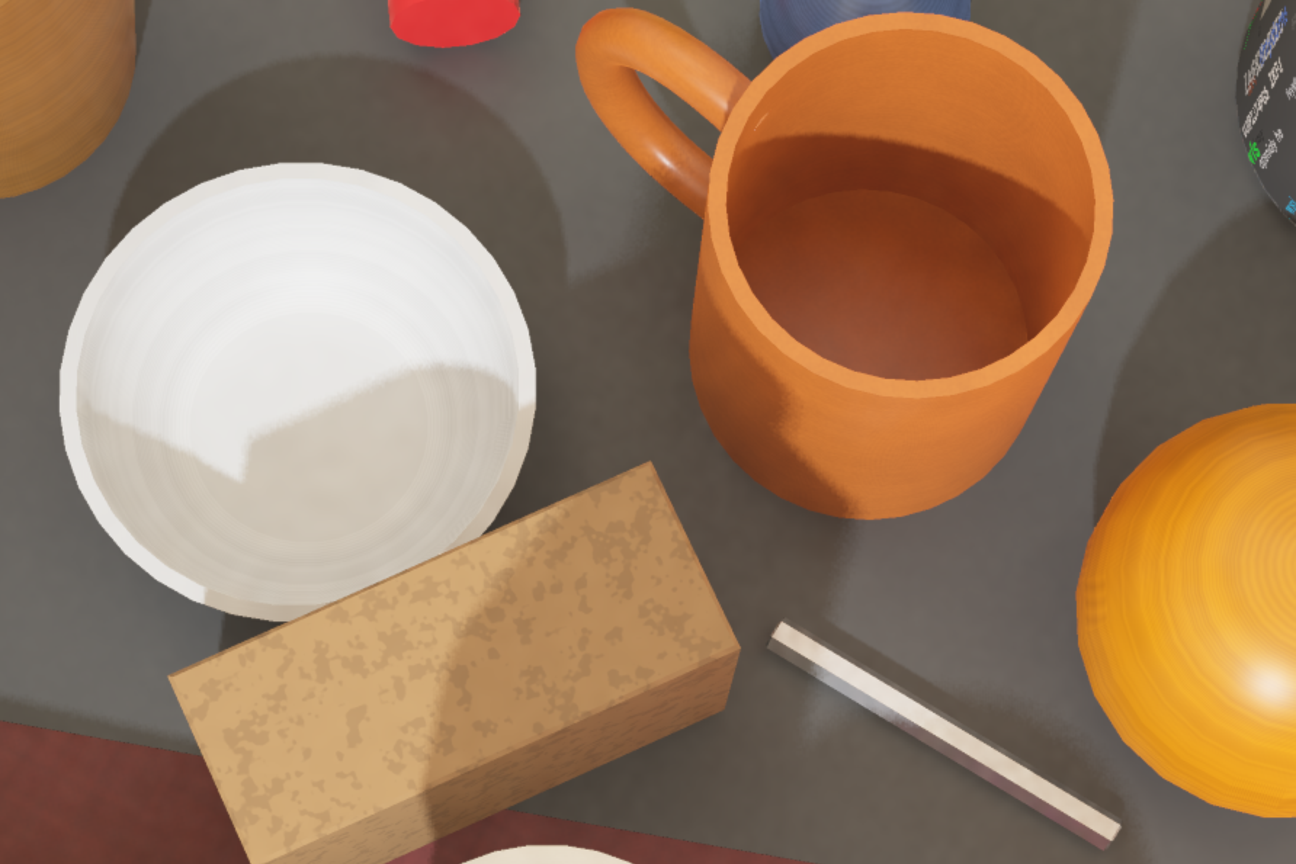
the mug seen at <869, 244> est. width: 7.3 centimetres
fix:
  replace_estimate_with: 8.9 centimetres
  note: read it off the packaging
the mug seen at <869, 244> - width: 8.9 centimetres
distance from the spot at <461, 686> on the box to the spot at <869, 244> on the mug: 16.4 centimetres
